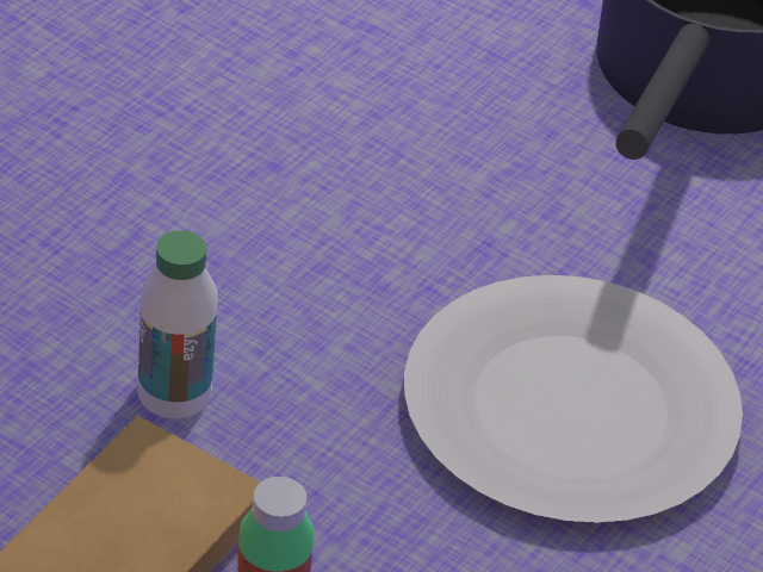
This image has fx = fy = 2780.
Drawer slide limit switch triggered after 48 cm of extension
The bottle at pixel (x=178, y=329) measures 5 cm across.
